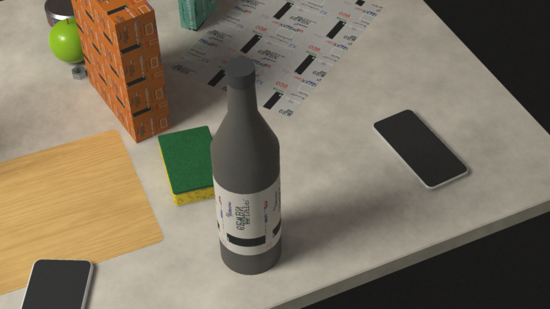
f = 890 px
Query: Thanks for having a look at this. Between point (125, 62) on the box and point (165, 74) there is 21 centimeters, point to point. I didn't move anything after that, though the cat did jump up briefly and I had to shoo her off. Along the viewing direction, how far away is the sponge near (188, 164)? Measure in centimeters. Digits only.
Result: 120
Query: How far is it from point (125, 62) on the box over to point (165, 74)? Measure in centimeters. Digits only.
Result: 21
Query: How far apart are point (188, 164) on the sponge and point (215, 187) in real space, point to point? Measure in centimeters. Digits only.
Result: 18
